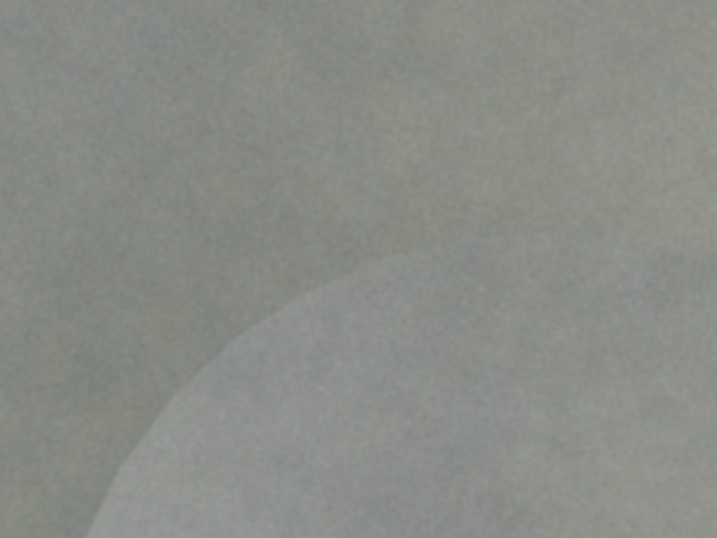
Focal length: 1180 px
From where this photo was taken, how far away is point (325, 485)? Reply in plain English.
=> The distance from the camera to point (325, 485) is 14.5 cm.
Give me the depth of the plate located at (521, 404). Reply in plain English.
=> The plate located at (521, 404) has a depth from the camera of 14.2 cm.
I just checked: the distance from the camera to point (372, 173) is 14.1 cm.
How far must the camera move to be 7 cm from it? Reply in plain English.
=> That would be 7.1 cm.
